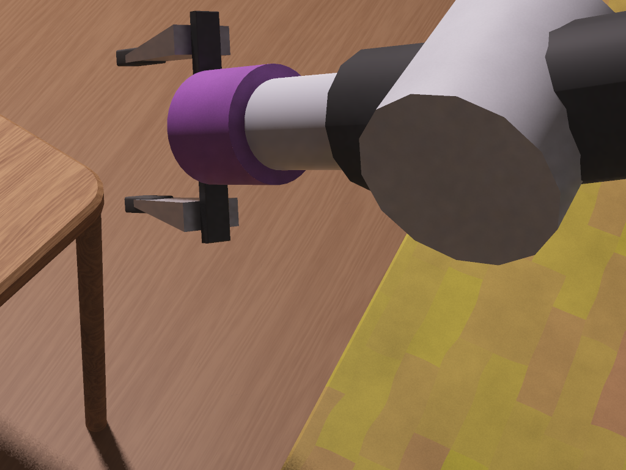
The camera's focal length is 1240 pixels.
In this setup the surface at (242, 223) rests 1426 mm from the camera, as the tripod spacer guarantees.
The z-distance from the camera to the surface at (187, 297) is 1350 mm.
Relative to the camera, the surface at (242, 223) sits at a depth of 1426 mm.
